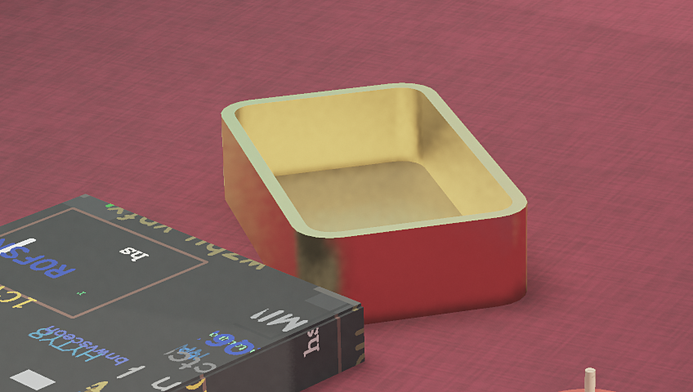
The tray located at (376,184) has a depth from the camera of 1.004 m.
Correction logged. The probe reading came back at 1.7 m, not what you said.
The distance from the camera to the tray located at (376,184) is 1.7 m.
